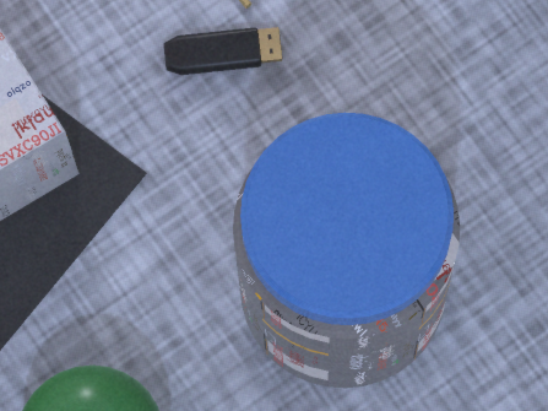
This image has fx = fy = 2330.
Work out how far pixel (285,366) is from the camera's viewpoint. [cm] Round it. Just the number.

92

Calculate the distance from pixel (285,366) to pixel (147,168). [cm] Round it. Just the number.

10

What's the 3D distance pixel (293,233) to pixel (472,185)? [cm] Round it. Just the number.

15

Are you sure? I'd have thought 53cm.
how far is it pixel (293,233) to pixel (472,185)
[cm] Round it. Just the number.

15

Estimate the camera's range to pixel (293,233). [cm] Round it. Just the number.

83

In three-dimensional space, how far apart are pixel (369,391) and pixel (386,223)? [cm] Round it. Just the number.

12

